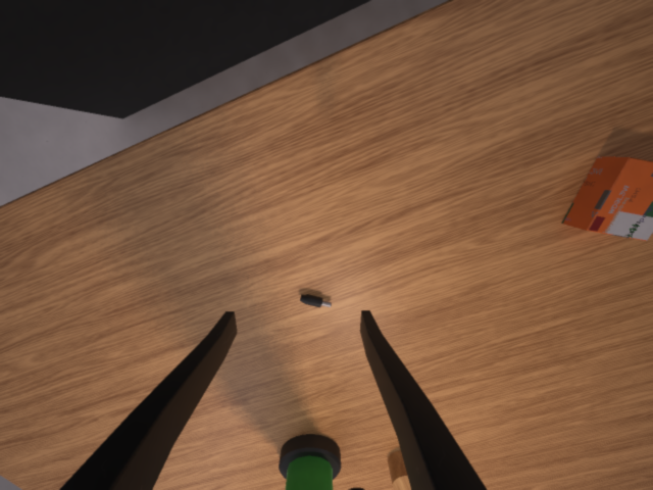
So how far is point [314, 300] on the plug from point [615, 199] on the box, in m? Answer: 0.276m
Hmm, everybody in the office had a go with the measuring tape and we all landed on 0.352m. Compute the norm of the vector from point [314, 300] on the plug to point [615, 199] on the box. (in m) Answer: 0.352m
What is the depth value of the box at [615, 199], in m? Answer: 0.251m
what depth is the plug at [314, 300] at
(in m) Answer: 0.313m
